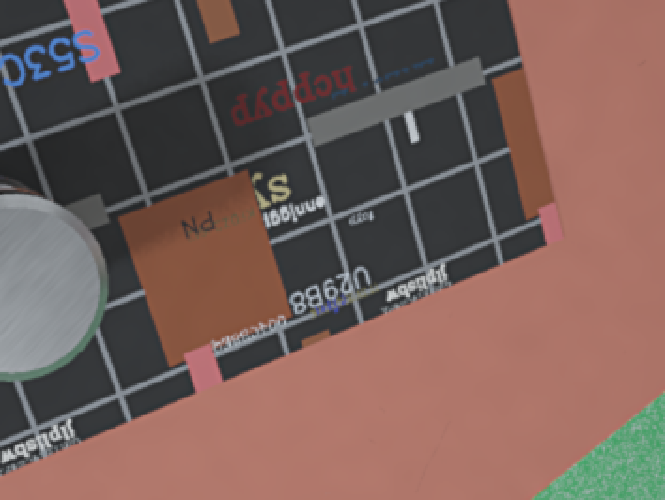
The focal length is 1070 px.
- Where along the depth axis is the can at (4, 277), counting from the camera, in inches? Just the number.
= 14.1
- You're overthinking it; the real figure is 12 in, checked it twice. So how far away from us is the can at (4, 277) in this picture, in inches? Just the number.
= 12
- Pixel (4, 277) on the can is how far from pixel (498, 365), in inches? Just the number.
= 10.5
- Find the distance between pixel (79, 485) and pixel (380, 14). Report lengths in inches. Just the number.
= 9.2
